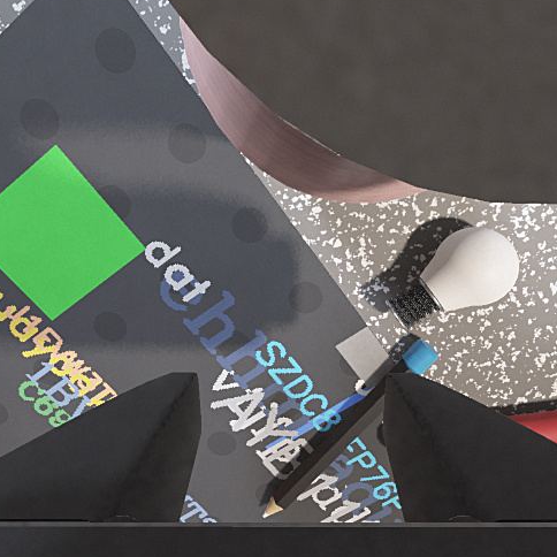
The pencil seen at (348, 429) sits 16 cm from the camera.
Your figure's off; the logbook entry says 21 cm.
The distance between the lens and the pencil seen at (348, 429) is 21 cm.
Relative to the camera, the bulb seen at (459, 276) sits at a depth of 16 cm.
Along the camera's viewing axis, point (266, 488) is 24 cm out.
